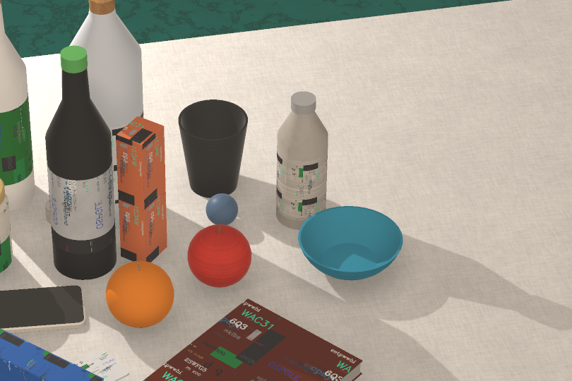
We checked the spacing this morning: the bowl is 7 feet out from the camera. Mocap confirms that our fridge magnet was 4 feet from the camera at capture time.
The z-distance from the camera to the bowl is 7 feet.
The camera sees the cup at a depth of 7 feet.
